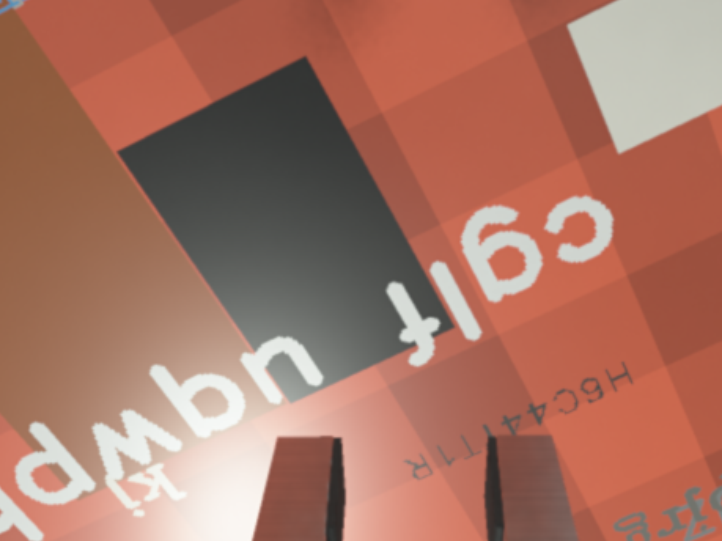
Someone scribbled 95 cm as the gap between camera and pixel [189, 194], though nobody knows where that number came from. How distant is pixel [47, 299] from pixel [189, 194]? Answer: about 3.2 cm
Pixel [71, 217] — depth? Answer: about 16.4 cm
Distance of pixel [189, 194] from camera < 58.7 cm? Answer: yes
